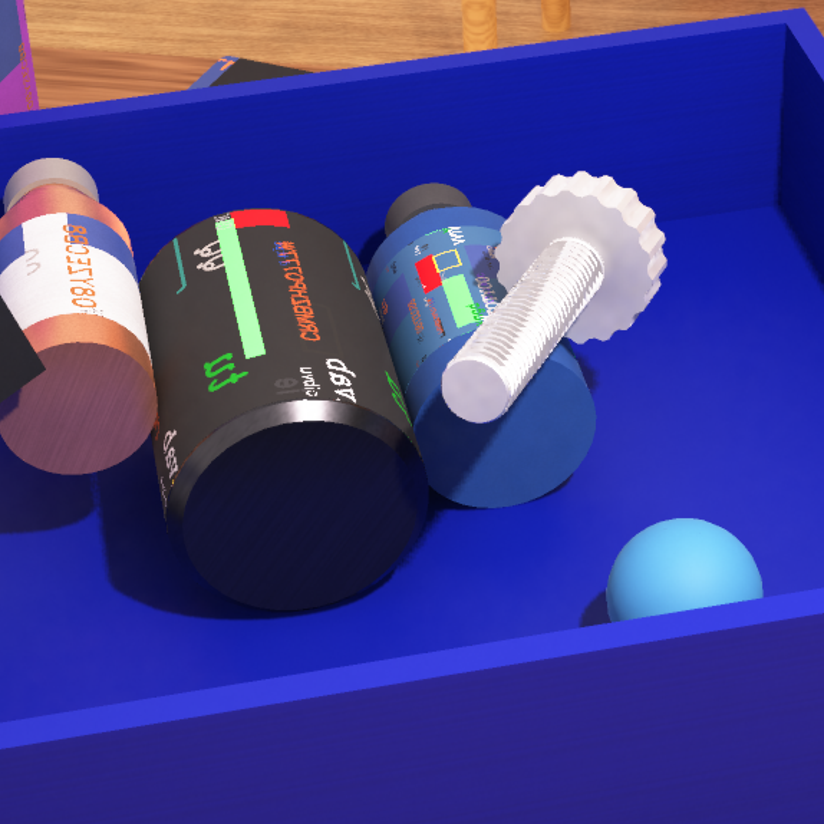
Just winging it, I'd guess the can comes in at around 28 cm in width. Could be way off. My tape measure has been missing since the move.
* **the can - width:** 7.1 cm
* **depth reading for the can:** 72.7 cm
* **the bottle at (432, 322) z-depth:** 79.7 cm
